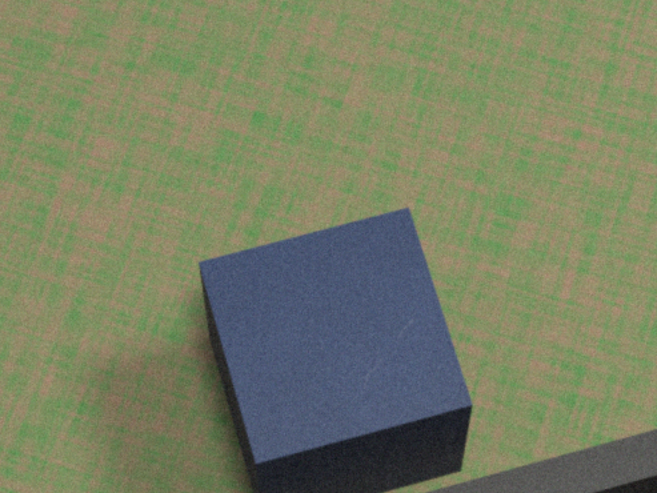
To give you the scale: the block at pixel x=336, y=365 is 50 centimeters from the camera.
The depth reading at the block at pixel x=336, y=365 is 50 centimeters.
